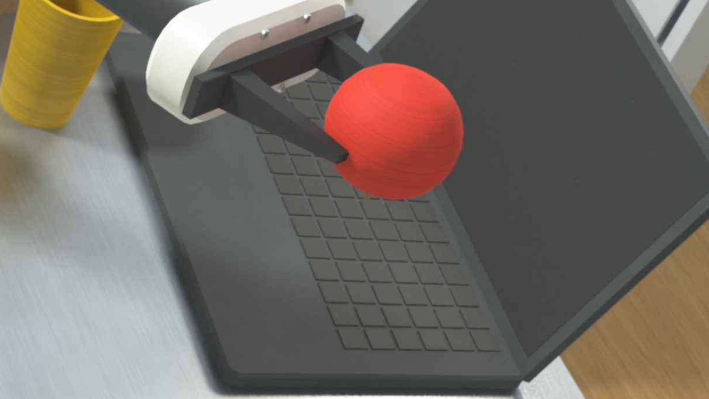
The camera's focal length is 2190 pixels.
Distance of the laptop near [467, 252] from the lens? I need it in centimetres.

143 centimetres or so.

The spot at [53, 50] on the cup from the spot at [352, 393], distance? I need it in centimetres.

Estimated: 28 centimetres.

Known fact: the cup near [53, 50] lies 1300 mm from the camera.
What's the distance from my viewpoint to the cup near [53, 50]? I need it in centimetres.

Depth: 130 centimetres.

